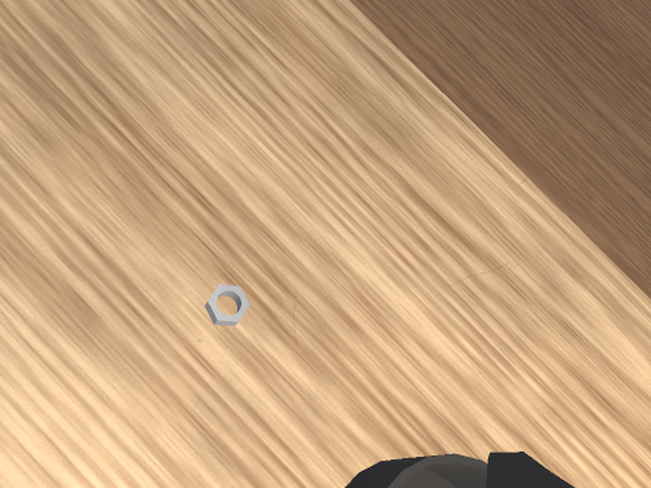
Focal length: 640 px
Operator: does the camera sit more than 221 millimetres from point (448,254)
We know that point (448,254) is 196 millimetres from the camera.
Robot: no
